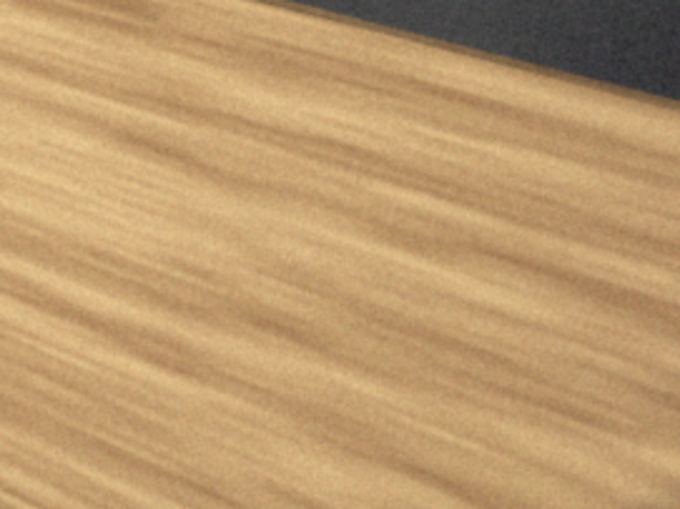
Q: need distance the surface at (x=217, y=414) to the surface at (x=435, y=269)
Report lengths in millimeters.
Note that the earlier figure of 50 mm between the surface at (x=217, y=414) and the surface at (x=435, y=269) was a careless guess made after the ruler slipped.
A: 40 mm
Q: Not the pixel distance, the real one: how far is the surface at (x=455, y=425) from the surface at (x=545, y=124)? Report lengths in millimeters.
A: 45 mm
